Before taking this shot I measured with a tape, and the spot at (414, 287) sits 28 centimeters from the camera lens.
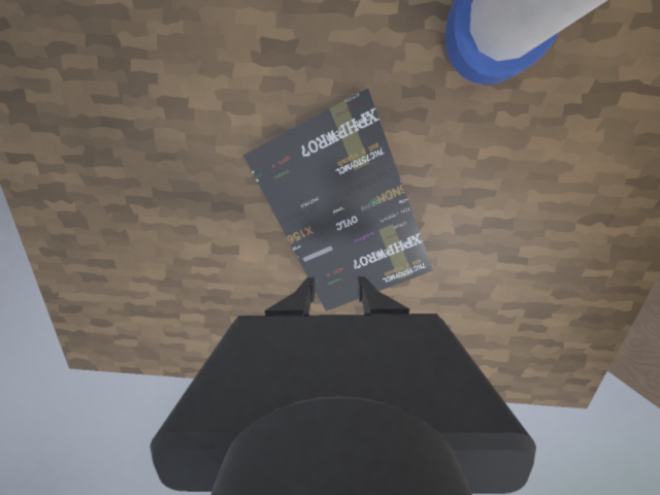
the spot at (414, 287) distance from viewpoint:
28 centimeters
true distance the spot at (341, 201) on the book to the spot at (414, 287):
14 centimeters
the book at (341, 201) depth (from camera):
24 centimeters
